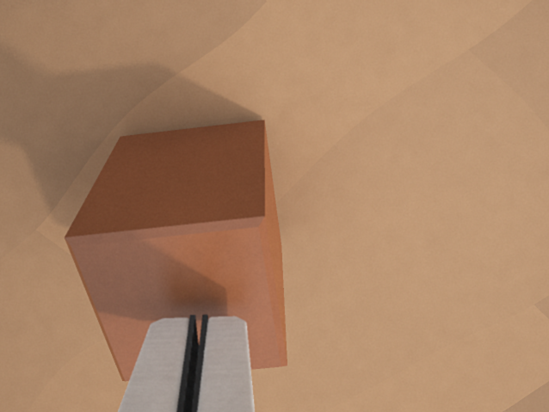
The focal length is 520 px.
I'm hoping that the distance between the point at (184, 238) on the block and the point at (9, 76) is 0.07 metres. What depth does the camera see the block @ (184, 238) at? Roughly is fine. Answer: It's 0.08 metres away.
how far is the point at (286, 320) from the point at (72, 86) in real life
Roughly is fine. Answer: About 0.08 metres apart.
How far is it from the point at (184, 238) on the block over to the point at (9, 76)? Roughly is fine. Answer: ~0.06 metres
